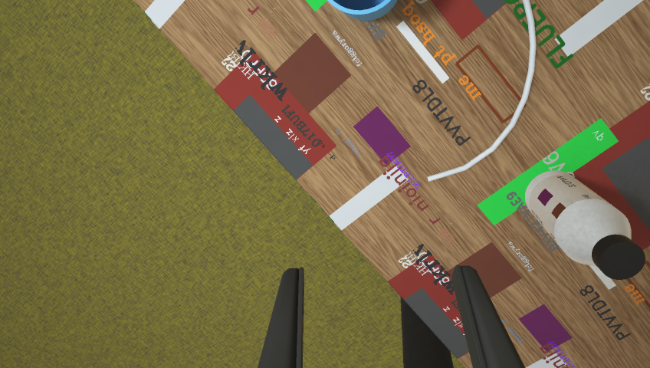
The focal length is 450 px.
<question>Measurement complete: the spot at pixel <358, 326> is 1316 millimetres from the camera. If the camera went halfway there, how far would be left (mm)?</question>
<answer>It works out to 658 millimetres.</answer>
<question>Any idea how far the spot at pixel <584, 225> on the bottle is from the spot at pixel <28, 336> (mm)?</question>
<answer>I get 1732 millimetres.</answer>
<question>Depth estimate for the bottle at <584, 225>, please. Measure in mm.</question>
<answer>Depth: 346 millimetres.</answer>
